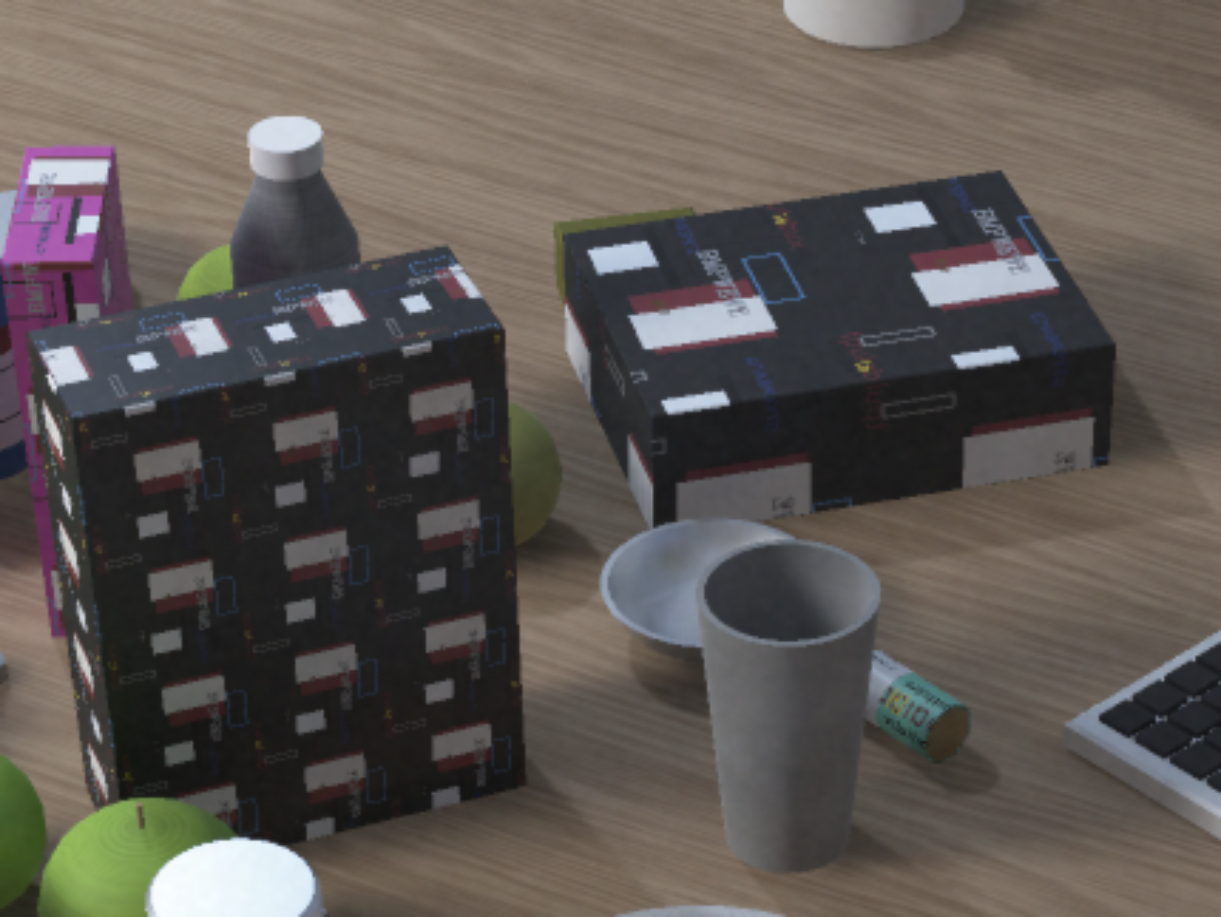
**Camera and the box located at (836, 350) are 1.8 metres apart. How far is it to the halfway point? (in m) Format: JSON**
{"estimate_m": 0.9}

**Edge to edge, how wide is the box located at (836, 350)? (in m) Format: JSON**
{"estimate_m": 0.22}

